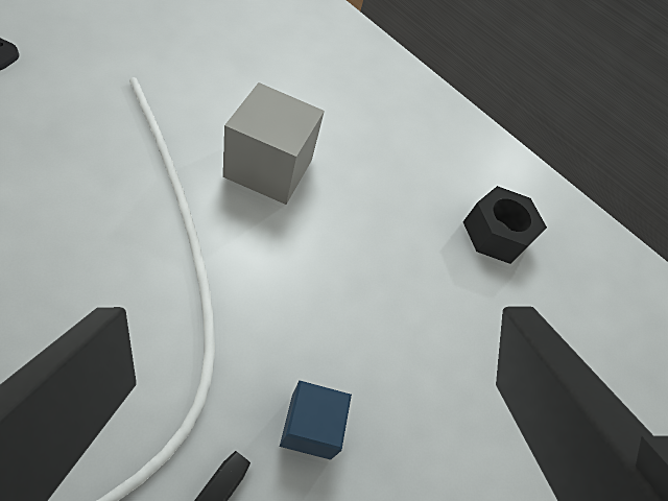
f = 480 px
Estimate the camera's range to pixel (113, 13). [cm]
33.8 cm.
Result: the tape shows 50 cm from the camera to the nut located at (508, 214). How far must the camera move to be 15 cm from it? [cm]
35 cm.
